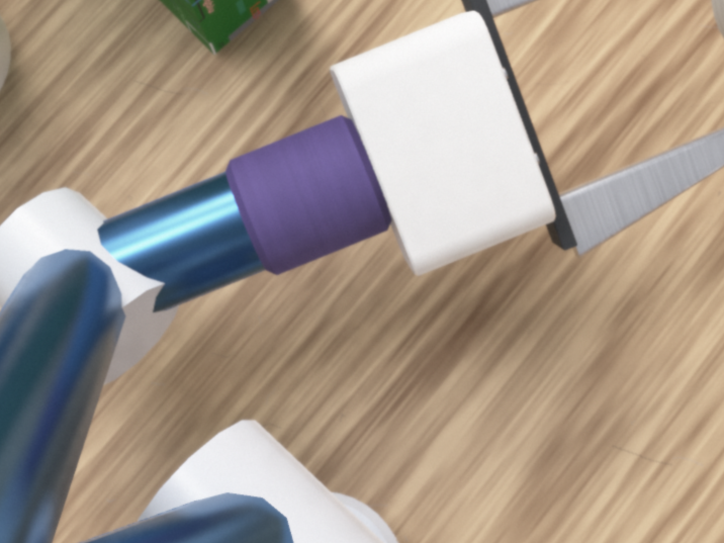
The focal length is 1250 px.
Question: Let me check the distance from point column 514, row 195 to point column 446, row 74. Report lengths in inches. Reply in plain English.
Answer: The vector from point column 514, row 195 to point column 446, row 74 has a length of 2 inches.

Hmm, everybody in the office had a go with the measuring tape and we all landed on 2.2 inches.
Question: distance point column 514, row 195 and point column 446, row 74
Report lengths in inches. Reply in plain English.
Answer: A string stretched from point column 514, row 195 to point column 446, row 74 would measure 2.2 inches.

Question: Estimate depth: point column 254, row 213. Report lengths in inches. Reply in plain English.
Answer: In camera coordinates, point column 254, row 213 has a depth of 19.6 inches.

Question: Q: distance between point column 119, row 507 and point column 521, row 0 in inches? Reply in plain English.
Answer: The direct distance between point column 119, row 507 and point column 521, row 0 works out to 12.2 inches.

